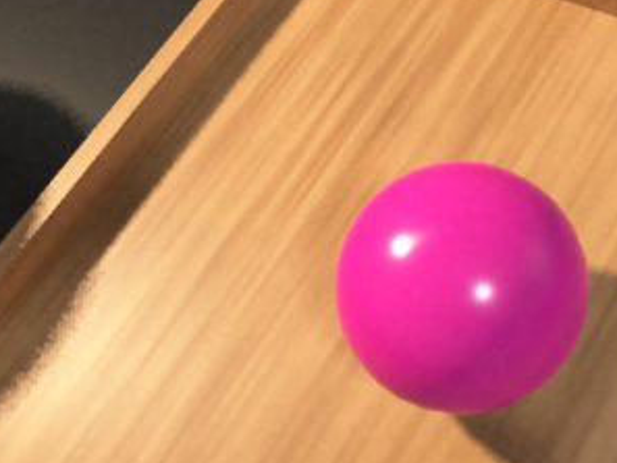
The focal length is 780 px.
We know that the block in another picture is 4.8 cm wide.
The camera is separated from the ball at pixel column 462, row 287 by 13.5 cm.
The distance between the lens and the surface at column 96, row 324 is 21.4 cm.
